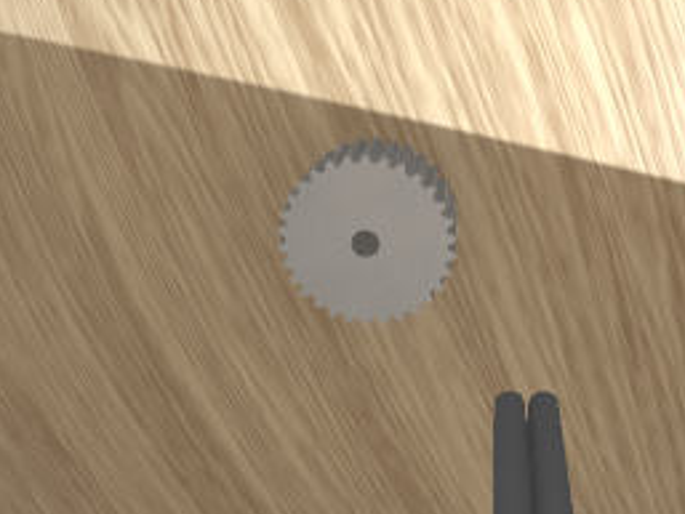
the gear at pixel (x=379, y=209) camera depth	151 mm
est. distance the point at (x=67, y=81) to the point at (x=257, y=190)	60 mm
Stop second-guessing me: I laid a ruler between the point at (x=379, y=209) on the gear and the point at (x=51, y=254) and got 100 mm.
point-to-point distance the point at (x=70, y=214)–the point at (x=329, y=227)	79 mm
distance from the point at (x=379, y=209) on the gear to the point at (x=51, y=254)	100 mm
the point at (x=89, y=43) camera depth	164 mm
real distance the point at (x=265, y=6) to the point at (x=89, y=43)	48 mm
